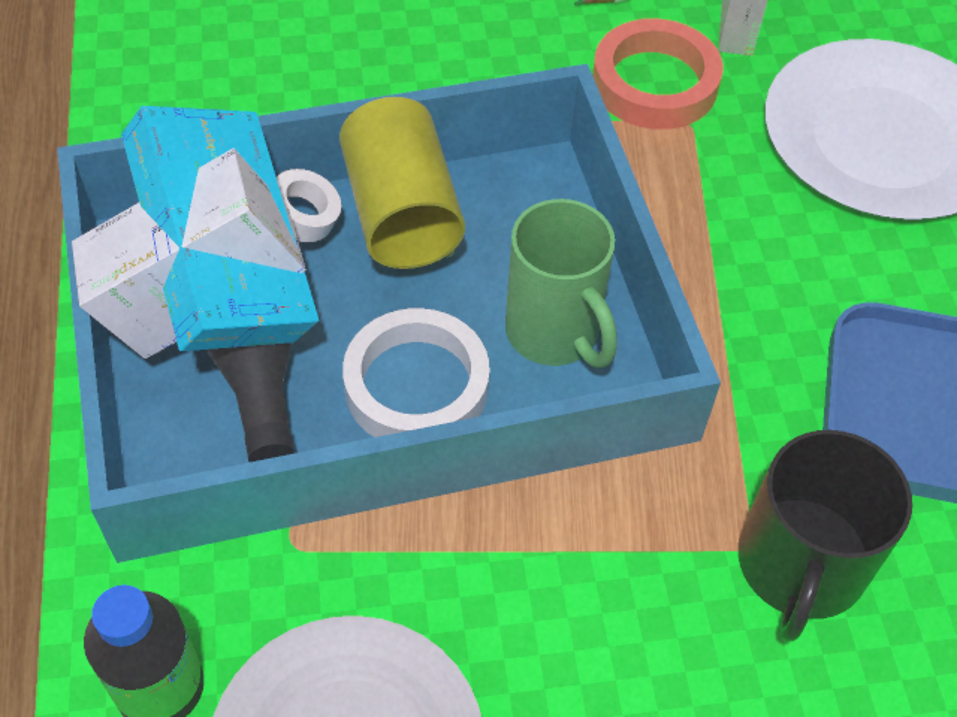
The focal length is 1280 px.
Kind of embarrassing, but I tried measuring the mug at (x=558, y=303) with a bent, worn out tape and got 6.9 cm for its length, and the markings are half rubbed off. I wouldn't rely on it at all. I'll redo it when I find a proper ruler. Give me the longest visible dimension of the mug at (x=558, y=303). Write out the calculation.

Depth ≈ 89.3 cm
Edges: (561, 199), (561, 365)
Size in pixels = 365 - 199 = 166 px
Actual size = depth × size in pixels / focal length = 89.3 × 166 / 1280 = 11.6 cm
